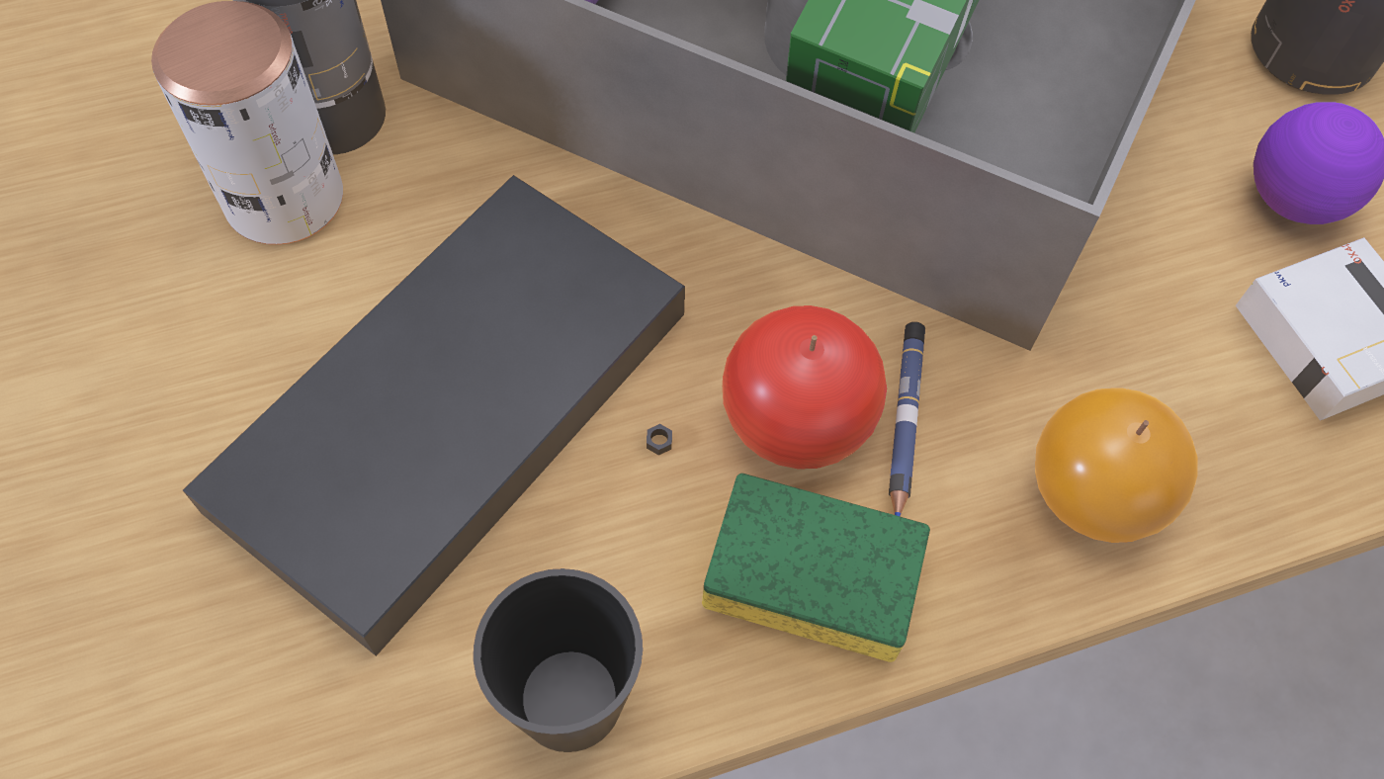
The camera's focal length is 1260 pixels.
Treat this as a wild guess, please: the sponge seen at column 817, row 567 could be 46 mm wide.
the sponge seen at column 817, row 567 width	66 mm
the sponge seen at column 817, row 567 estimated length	95 mm
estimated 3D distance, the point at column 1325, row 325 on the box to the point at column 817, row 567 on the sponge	303 mm
